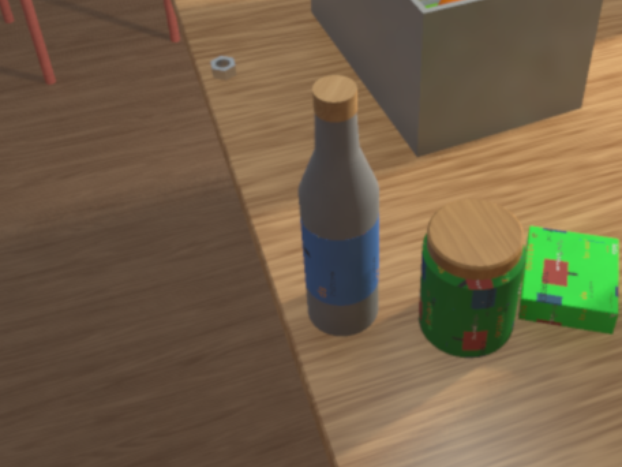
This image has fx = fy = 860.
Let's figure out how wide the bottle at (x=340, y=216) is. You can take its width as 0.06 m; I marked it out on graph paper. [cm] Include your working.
Actual size ≈ 6.0 cm (your figure)
No estimate is needed, so the answer is 6.0 cm.
